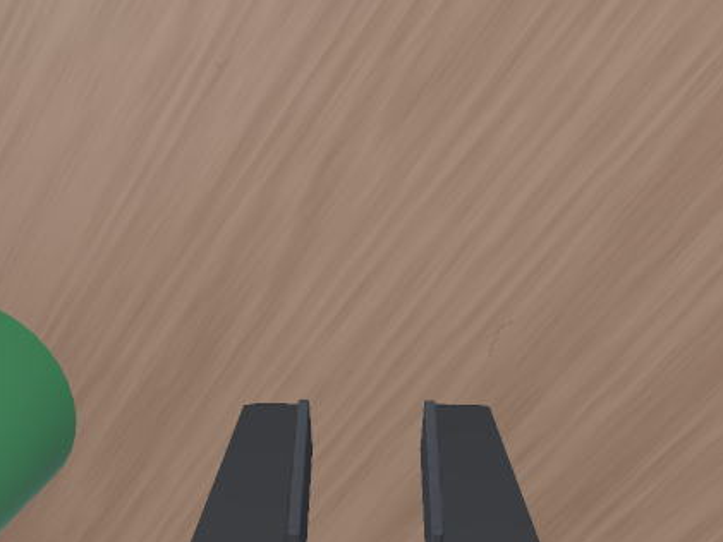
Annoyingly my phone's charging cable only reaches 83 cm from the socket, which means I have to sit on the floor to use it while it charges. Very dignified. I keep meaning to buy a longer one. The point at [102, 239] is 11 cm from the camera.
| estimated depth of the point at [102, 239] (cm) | 11 |
